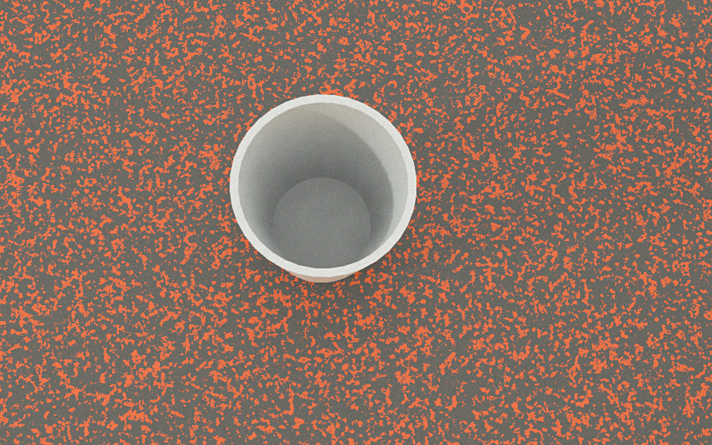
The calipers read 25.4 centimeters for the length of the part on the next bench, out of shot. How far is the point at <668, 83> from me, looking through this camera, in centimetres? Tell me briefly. Roughly 55.5 centimeters.
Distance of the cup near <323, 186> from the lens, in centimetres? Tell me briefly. Roughly 53.7 centimeters from the viewpoint.
